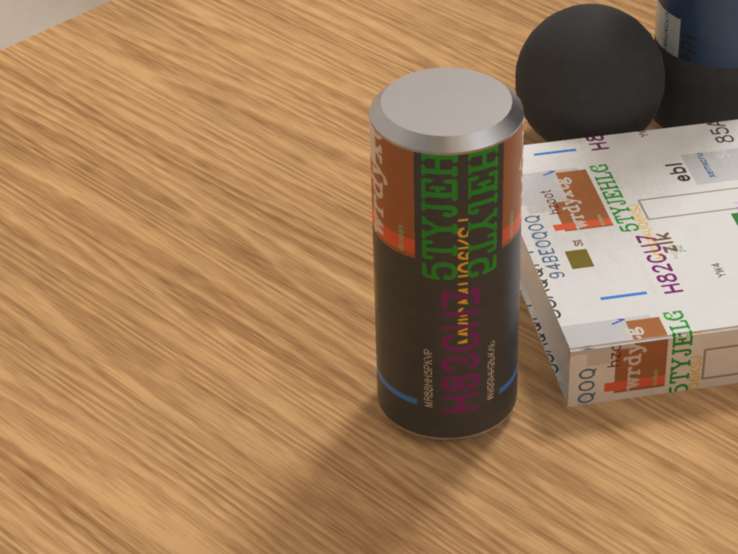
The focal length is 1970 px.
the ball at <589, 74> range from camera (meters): 0.843
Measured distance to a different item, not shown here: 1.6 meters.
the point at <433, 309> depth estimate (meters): 0.692
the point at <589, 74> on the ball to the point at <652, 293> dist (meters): 0.128
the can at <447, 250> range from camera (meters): 0.677
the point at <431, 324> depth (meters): 0.697
